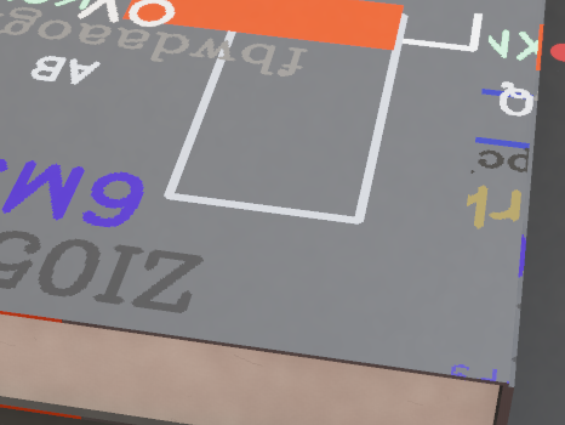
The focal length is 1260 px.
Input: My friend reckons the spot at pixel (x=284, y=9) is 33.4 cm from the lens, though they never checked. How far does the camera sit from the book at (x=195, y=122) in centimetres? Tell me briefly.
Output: In camera coordinates, the book at (x=195, y=122) has a depth of 27.6 cm.
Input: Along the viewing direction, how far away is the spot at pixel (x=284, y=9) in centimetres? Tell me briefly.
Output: The spot at pixel (x=284, y=9) has a depth from the camera of 30.7 cm.
